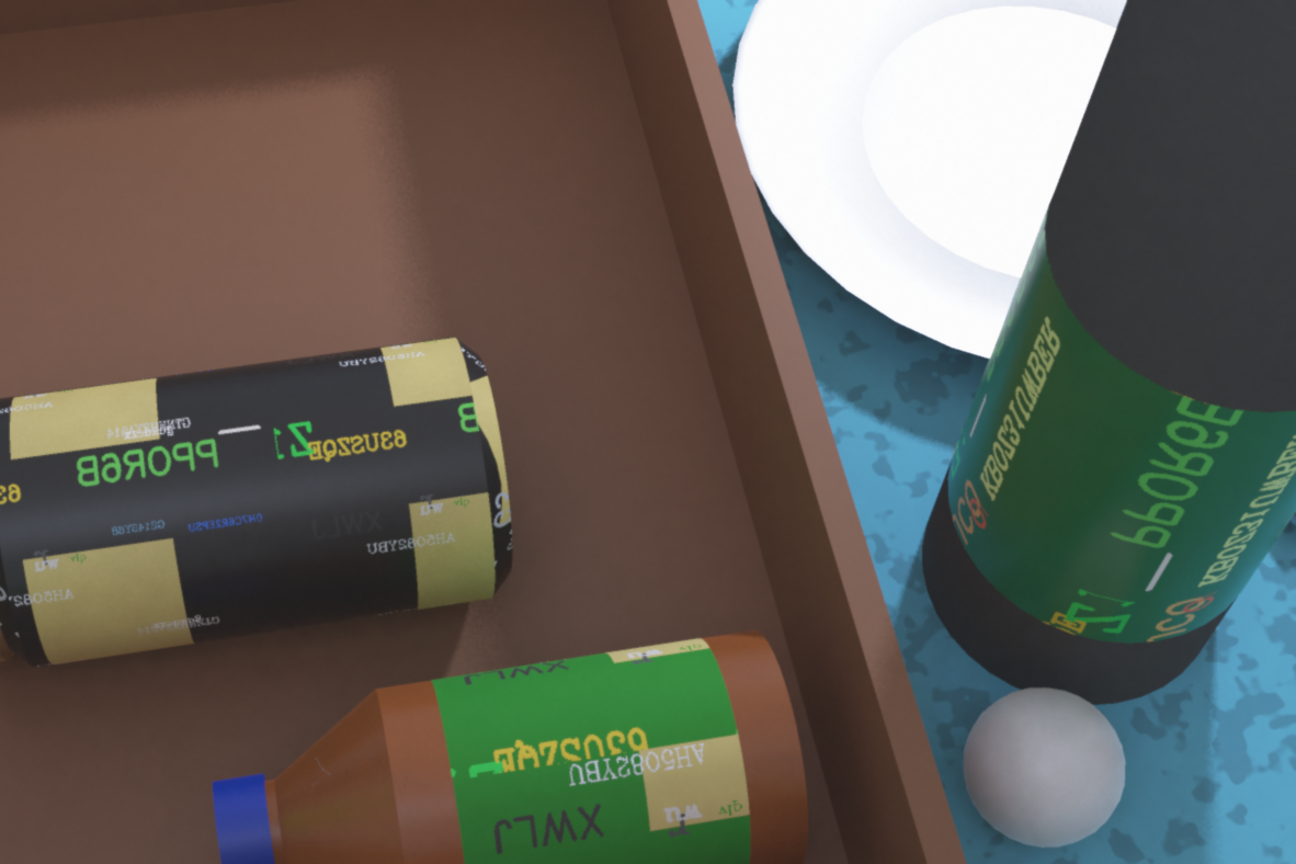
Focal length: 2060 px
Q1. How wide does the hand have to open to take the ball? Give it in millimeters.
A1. About 41 mm

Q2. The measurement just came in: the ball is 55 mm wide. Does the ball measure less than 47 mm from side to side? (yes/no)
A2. No

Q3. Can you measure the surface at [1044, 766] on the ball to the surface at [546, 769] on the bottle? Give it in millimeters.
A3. About 178 mm

